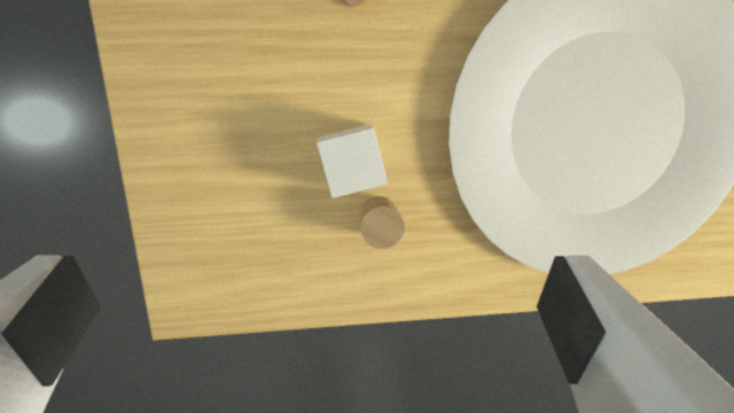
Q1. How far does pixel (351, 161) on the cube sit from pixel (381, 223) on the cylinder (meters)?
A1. 0.056

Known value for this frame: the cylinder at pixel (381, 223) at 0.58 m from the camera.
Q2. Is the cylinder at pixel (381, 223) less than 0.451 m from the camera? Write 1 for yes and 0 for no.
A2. 0

